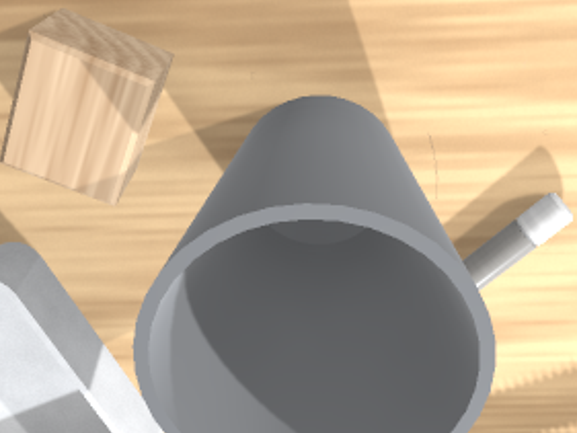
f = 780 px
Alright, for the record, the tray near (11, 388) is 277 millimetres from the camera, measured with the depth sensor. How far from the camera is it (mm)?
277 millimetres.
